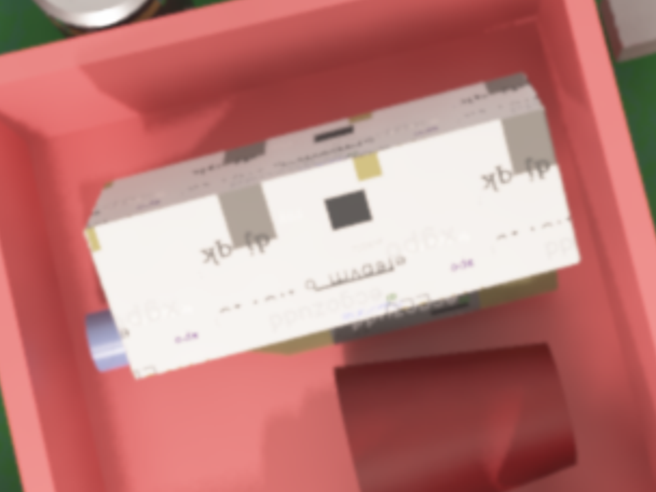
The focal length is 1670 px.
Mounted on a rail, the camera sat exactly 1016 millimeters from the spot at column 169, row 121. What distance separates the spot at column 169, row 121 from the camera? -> 1016 millimeters.
